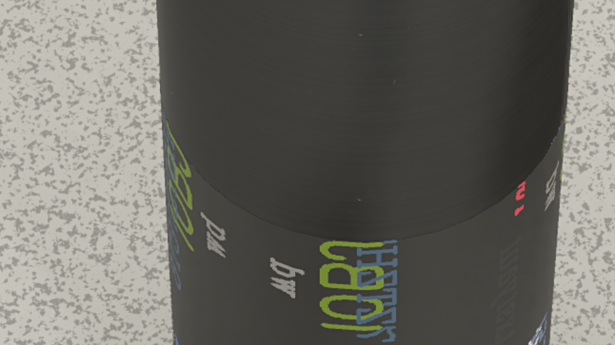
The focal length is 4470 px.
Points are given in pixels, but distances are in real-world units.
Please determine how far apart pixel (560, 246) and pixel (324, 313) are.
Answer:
Estimated: 17.5 cm.
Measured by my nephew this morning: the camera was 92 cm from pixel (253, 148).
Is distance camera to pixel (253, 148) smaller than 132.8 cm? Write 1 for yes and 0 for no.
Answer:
1
